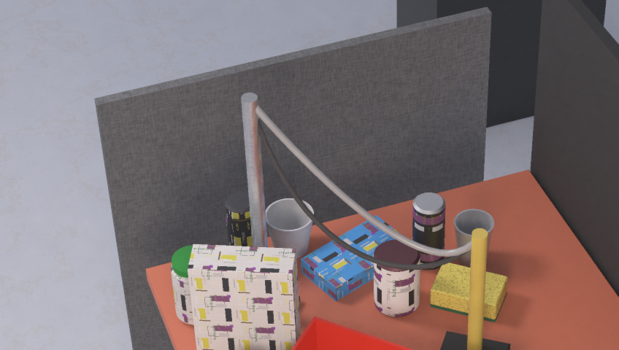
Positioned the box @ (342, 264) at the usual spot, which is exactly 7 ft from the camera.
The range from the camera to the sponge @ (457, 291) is 7 ft.
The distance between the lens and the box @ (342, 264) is 7 ft.
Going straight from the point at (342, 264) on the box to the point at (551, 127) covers 1 ft.
